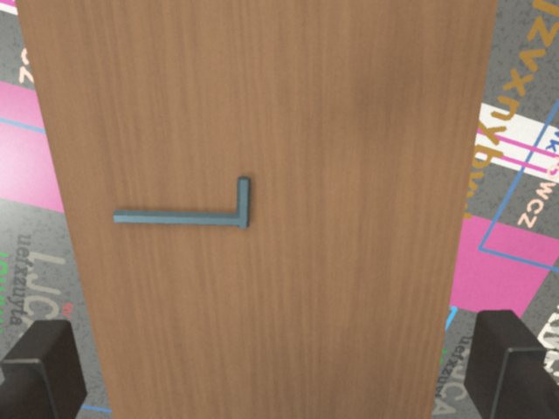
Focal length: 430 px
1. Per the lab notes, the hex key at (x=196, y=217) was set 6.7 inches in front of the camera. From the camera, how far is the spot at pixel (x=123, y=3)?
5.7 inches
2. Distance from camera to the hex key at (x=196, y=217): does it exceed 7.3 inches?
no
